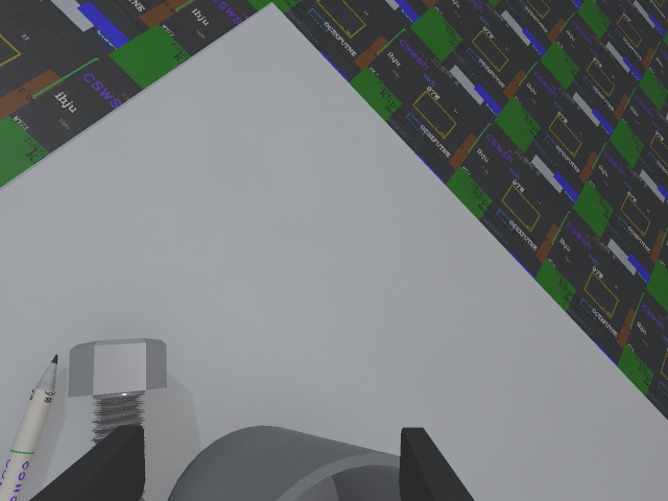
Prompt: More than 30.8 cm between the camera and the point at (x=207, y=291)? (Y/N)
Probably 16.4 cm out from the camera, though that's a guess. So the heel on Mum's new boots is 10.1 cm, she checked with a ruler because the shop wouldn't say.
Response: N

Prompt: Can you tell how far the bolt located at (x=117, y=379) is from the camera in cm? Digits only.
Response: 17.7

